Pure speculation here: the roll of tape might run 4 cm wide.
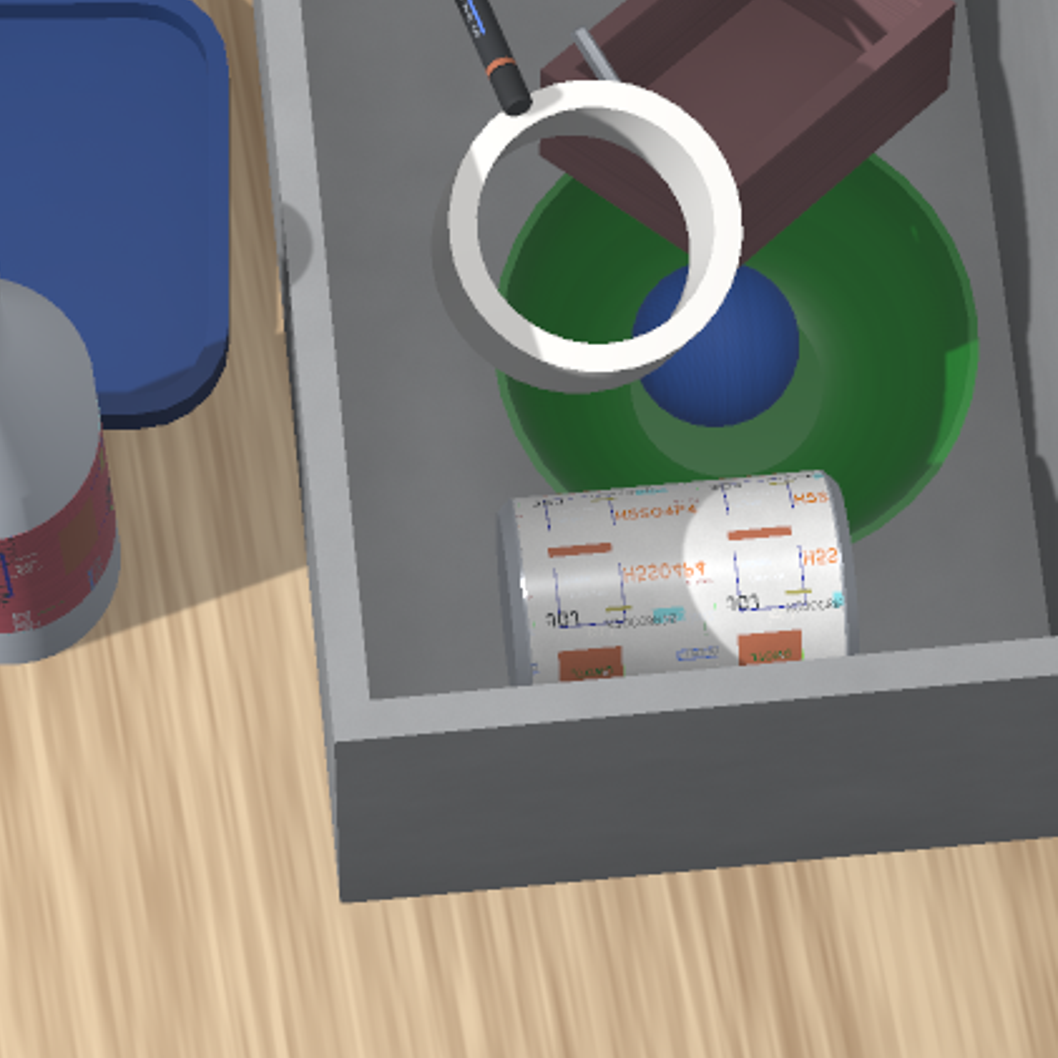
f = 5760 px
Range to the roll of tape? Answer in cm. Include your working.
Actual size ≈ 10.1 cm
Opposite edges: (473, 348), (697, 124)
Size in the image = √((697 − 473)² + (348 − 124)²) = 317 px
Depth = focal length × actual size / size in the image = 5760 × 10.1 / 317 = 183.5 cm
